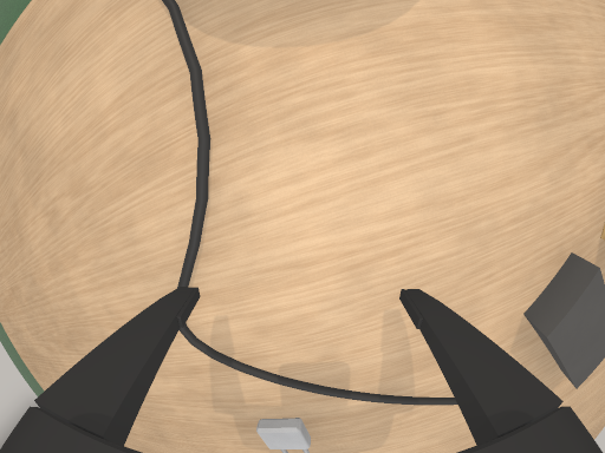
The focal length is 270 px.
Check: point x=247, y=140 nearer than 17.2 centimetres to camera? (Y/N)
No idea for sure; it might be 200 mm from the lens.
Y
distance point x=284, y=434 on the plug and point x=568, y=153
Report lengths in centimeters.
26.8
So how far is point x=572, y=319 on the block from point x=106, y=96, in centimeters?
31.4
